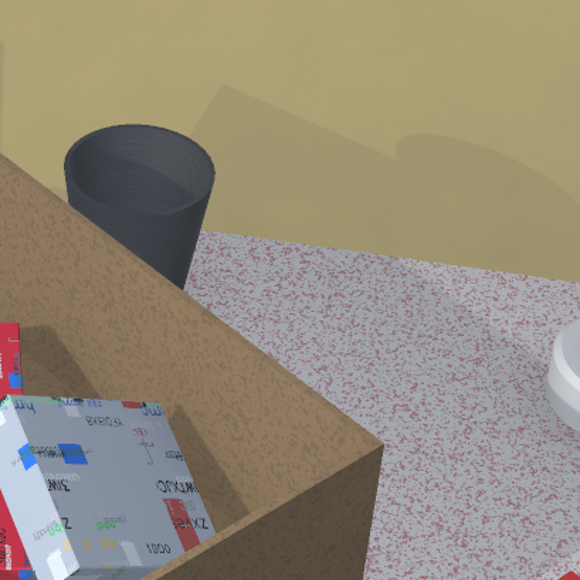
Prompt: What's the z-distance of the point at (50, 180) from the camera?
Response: approximately 1.88 meters

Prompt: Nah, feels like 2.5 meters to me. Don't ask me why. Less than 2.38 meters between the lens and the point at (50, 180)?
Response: yes

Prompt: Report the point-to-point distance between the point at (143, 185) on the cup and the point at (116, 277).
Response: approximately 0.16 meters

